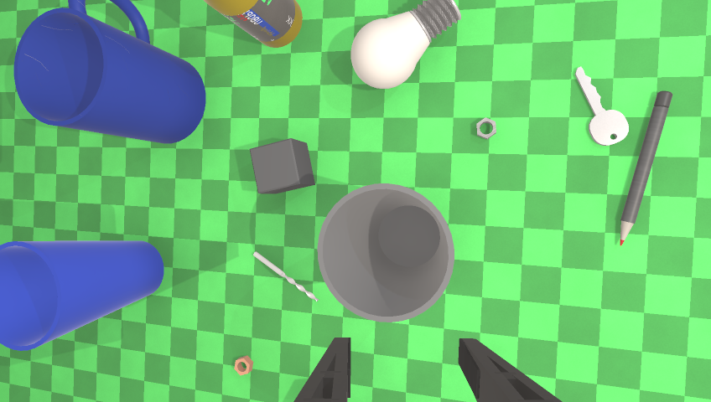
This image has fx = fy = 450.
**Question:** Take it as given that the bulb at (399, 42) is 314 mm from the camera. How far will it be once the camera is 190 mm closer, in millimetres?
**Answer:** 124

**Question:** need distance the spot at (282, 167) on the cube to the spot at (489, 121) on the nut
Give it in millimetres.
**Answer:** 162

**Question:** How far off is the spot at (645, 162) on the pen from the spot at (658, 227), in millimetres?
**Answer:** 48

